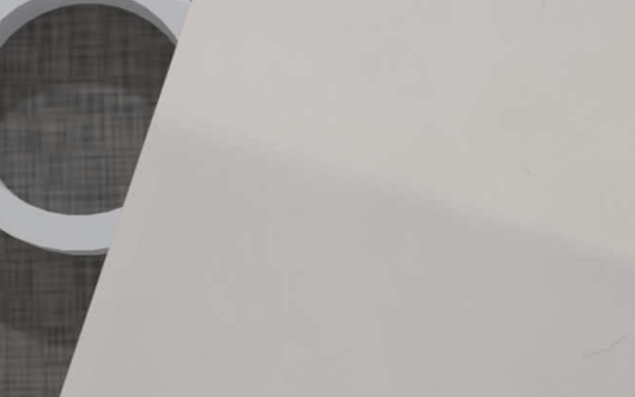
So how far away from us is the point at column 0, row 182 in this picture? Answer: 54.3 cm
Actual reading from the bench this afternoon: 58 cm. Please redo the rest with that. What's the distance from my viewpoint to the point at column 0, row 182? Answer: 58 cm
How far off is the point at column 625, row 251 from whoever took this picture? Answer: 29.3 cm
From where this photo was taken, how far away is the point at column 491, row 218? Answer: 29.2 cm
